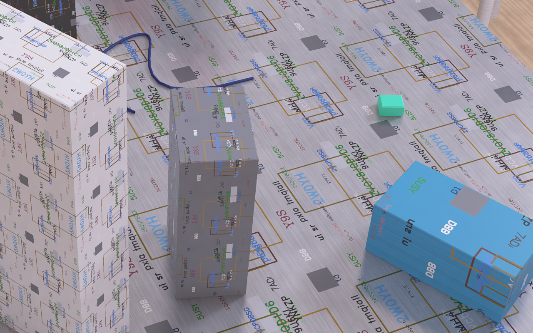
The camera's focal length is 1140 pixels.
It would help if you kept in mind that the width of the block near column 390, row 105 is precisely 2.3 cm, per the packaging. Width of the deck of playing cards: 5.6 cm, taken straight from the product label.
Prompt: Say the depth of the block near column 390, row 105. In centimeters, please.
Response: about 101.4 cm

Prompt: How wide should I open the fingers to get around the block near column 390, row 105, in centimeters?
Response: 2.3 cm

